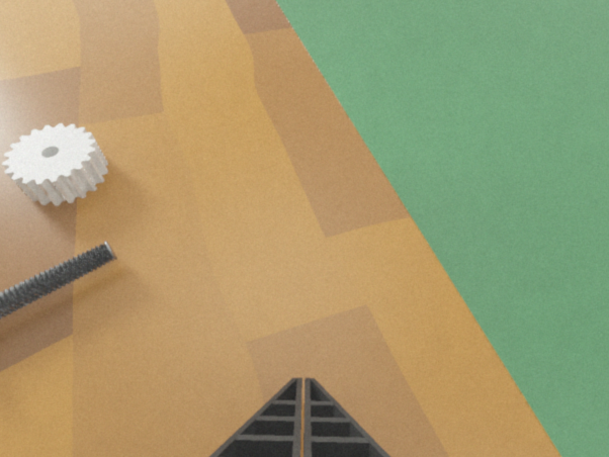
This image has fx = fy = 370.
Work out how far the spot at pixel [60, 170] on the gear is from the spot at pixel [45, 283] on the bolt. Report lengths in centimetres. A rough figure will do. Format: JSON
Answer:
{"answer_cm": 6}
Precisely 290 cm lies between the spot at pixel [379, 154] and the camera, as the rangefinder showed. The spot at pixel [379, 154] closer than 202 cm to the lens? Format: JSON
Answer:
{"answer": false}
